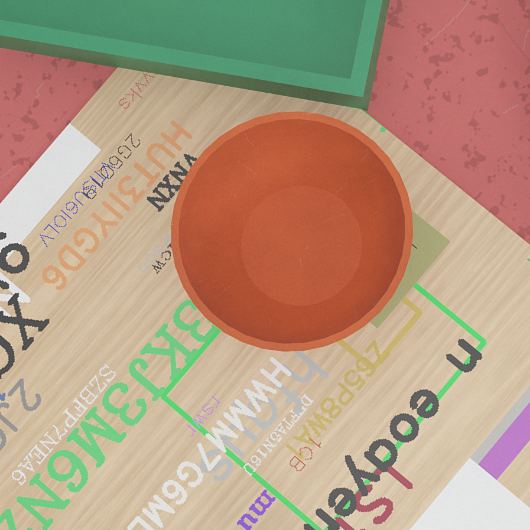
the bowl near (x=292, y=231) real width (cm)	9
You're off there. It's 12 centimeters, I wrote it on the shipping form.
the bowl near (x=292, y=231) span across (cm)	12
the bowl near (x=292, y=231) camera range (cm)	103
